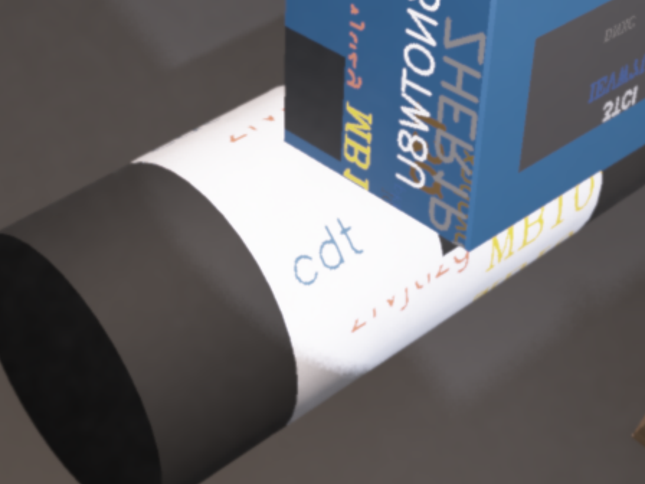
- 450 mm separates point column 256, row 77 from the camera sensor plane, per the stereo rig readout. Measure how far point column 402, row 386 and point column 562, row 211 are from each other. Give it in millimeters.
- 67 millimeters.
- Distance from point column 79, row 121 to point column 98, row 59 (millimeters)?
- 25 millimeters.
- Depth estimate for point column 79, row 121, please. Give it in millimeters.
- 423 millimeters.
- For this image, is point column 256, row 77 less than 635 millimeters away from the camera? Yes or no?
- Yes.
